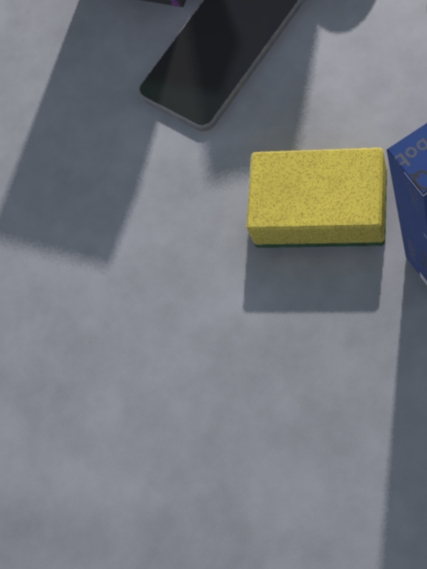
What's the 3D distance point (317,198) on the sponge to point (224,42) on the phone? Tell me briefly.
Approximately 18.2 centimeters.
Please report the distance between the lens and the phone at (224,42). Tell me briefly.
Close to 90.9 centimeters.
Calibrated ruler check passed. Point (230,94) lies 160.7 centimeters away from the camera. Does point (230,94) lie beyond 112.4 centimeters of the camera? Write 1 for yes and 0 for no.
1
